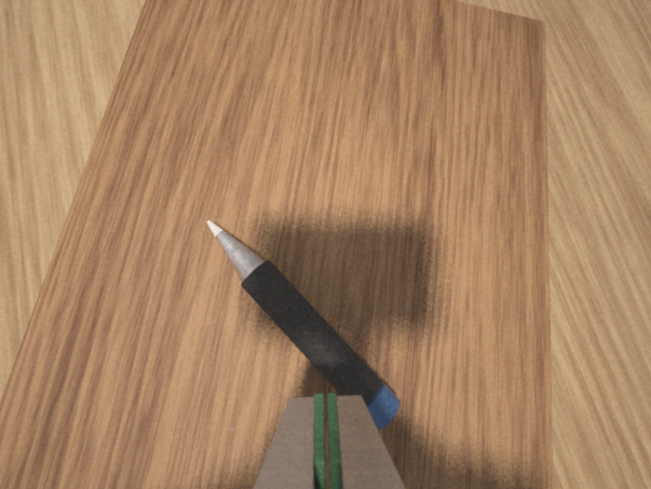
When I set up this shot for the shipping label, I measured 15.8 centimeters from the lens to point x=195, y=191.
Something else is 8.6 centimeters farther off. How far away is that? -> 24.4 centimeters
